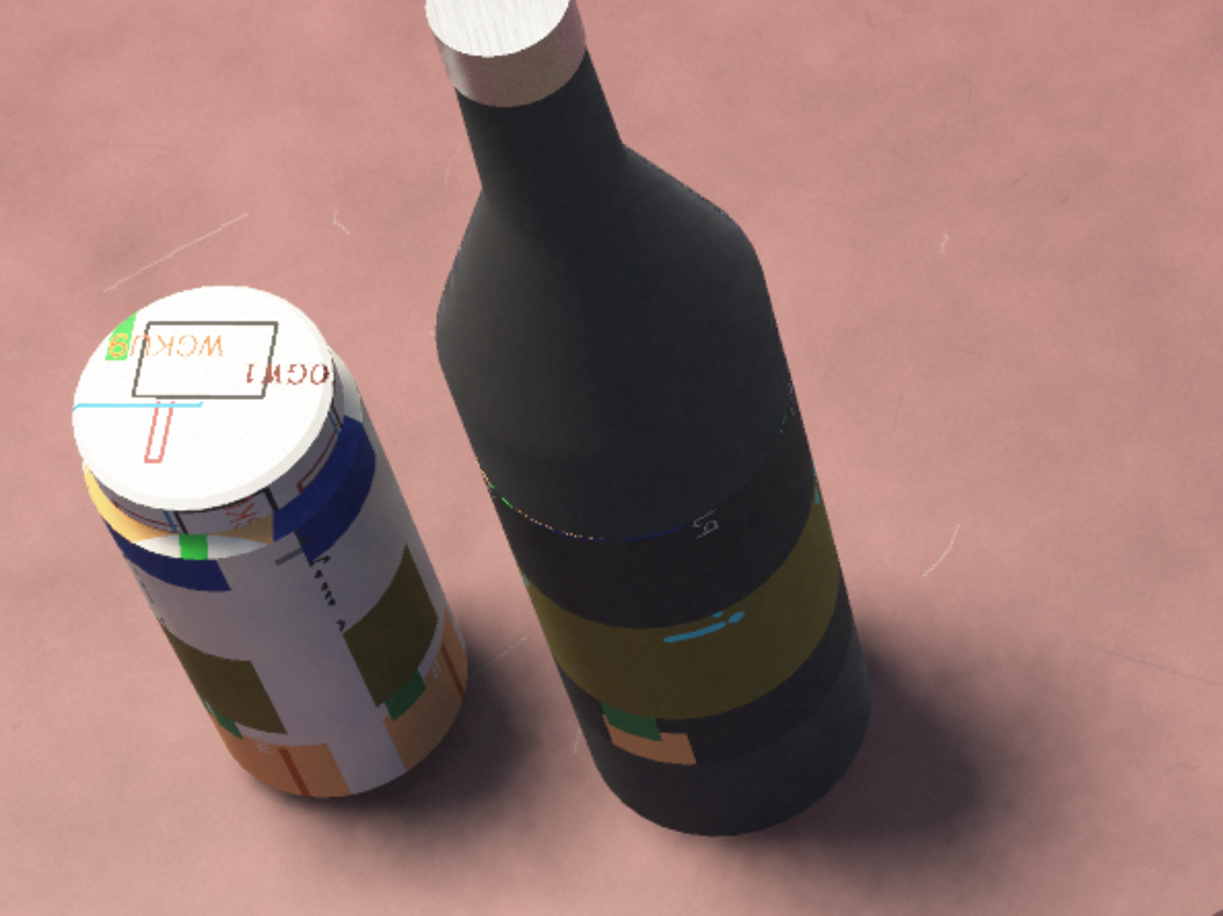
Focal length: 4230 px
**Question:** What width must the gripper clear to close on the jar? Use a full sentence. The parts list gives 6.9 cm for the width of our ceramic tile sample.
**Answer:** Edge to edge, the jar spans 6.7 cm.

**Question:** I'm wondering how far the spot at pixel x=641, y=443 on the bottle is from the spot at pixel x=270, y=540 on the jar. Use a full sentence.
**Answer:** A string stretched from the spot at pixel x=270, y=540 on the jar to the spot at pixel x=641, y=443 on the bottle would measure 11.6 cm.

